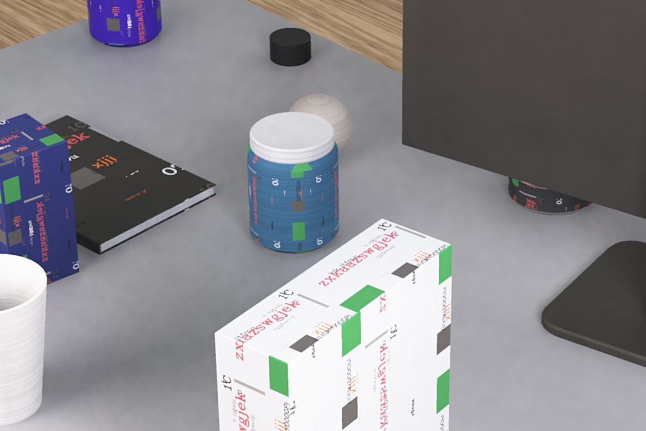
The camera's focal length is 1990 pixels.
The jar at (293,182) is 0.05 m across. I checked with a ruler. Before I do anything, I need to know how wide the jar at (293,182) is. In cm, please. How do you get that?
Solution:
Real span = 5.0 cm (as stated)
Answer: 5.0 cm
